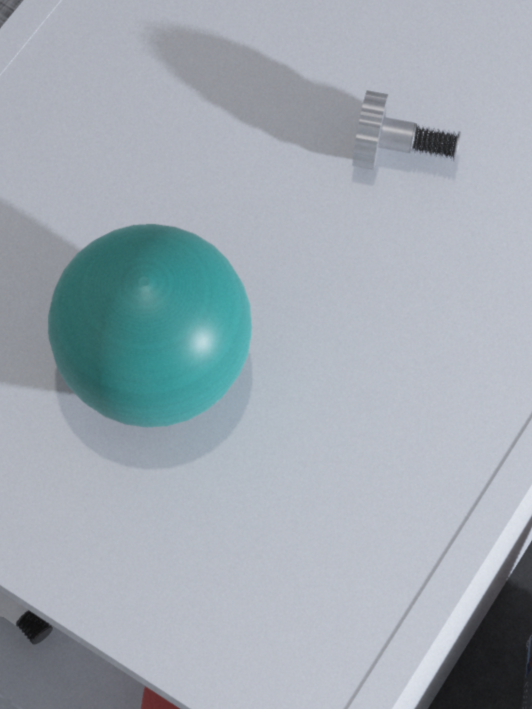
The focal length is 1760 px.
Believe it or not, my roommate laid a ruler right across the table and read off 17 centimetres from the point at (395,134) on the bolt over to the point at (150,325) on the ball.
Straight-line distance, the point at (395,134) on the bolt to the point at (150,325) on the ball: 17 centimetres.
